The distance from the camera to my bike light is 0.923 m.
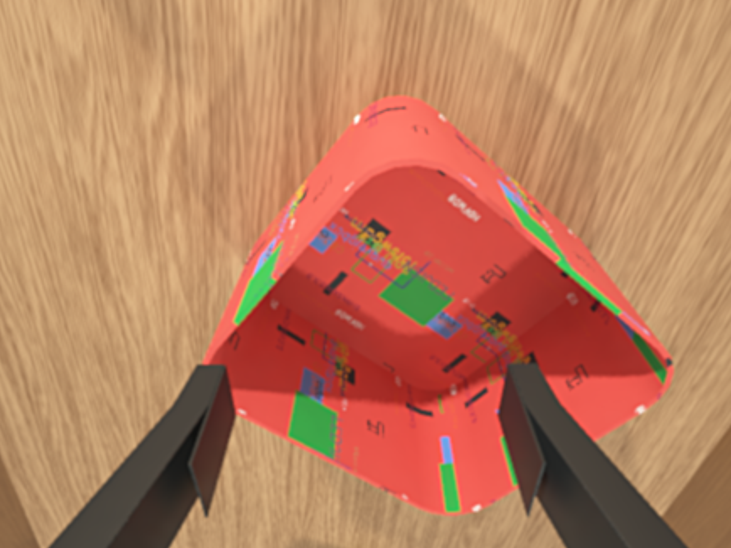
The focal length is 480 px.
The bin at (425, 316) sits 0.287 m from the camera.
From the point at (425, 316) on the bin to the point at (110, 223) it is 0.184 m.
